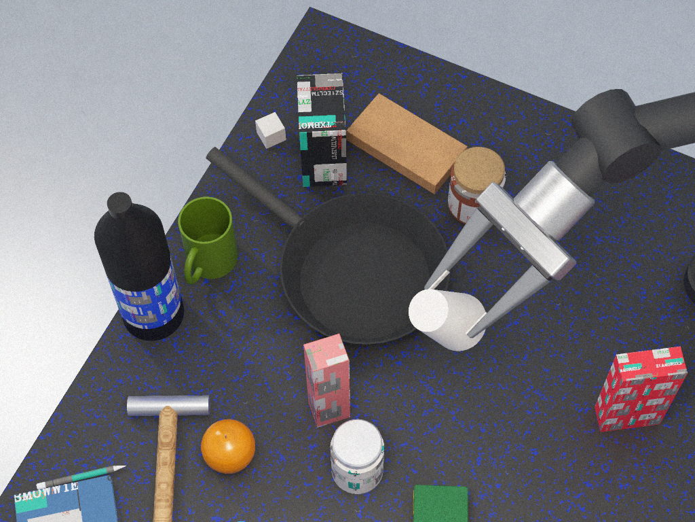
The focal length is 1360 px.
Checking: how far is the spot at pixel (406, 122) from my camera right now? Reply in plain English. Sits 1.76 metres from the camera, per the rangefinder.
Seen from the camera, the spot at pixel (406, 122) lies at a depth of 1.76 metres.

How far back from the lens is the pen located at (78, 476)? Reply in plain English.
The camera is separated from the pen located at (78, 476) by 1.56 metres.

